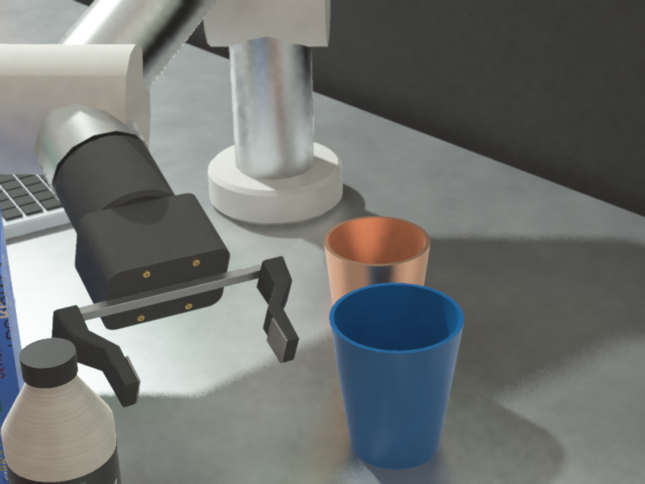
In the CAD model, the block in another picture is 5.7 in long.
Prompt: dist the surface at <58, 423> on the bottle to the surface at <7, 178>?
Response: about 22.5 in

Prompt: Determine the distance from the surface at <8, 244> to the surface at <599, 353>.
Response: about 20.6 in

